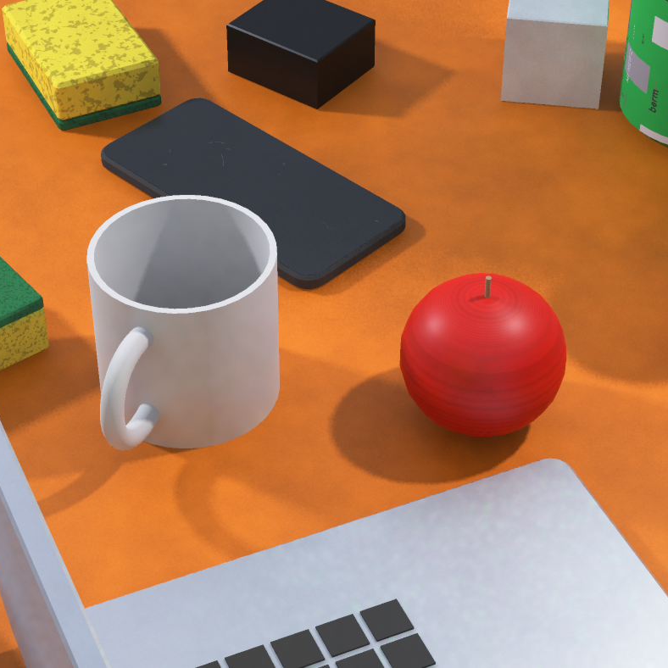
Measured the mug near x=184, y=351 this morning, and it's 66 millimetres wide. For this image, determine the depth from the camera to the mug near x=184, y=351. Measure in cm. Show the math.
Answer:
Real span ≈ 6.6 cm, as given
Edges: (93, 324), (277, 318)
Apparent span = √((277 − 93)² + (324 − 318)²) = 184 px
Focal length ≈ 1870 px
Distance from the camera = focal length × real span / apparent span = 1870 × 6.6 / 184 = 67.1 cm
